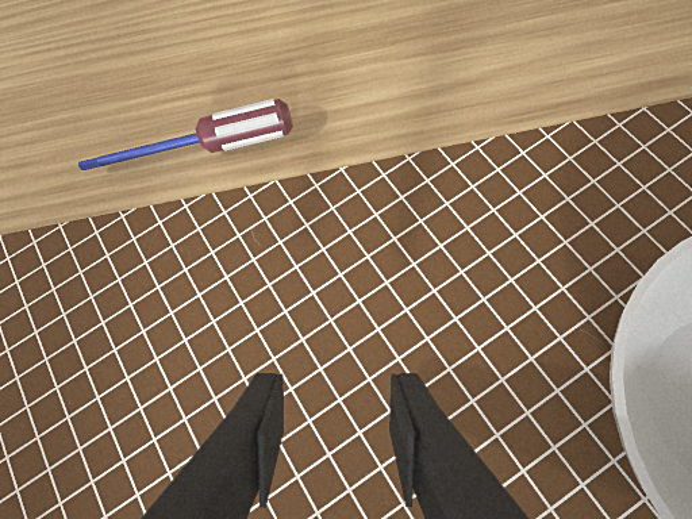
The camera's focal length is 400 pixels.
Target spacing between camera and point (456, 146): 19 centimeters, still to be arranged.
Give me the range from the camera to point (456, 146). 18.7 centimeters
